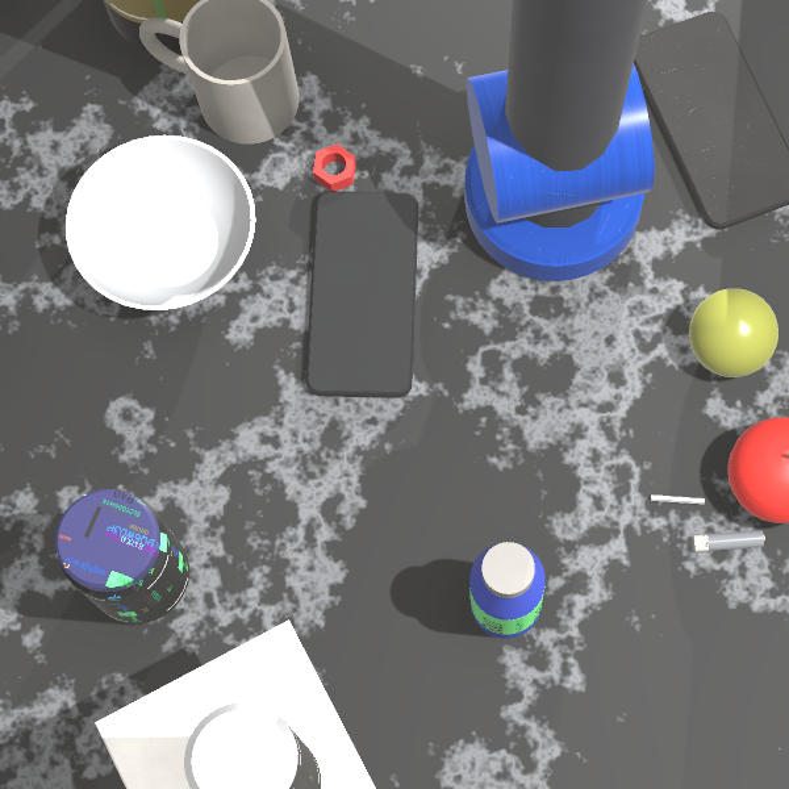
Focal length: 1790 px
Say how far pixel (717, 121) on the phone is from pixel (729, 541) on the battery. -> 29 centimetres.
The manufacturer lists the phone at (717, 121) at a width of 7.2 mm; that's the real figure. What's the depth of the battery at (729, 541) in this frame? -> 112.1 centimetres.
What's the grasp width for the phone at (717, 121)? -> Roughly 7.2 centimetres. The 7.2 mm figure must have the wrong number or unit.
